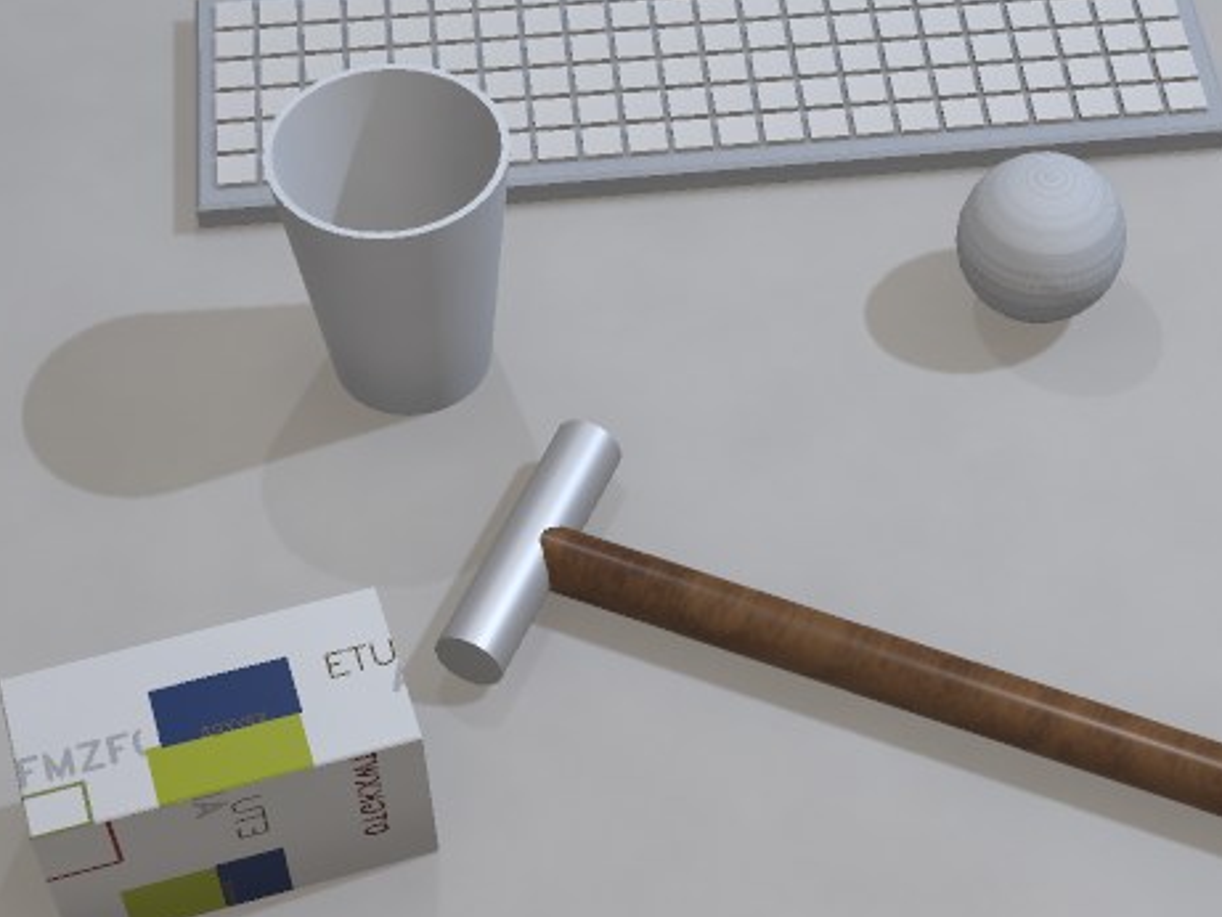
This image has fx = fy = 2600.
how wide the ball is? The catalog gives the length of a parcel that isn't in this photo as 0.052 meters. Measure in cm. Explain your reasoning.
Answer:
Distance ≈ 100.8 cm
Opposite edges: (958, 237), (1125, 237)
Size in pixels = 1125 - 958 = 167 px
Physical size = distance · size in pixels / focal length = 100.8 · 167 / 2600 = 6.5 cm
